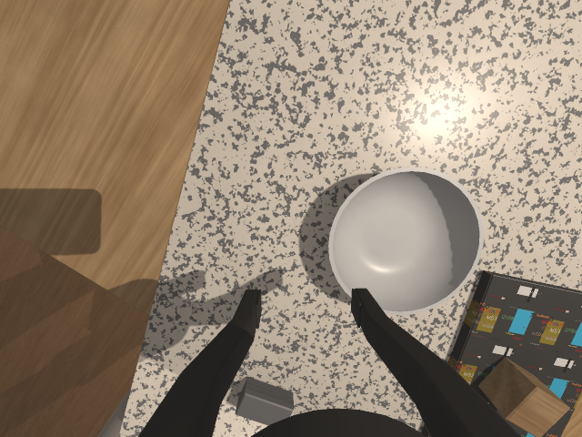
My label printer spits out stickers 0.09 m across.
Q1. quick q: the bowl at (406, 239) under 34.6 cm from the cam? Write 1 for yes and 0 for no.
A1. 1

